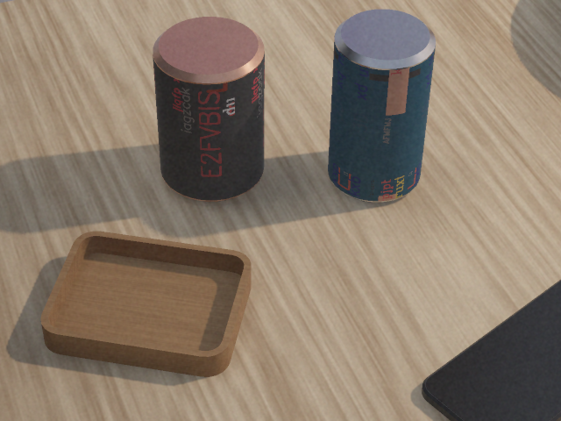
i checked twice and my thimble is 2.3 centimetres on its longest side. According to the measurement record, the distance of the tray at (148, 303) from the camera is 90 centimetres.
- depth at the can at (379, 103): 91.6 centimetres
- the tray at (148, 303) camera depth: 90 centimetres
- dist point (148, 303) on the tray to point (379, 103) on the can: 22.2 centimetres
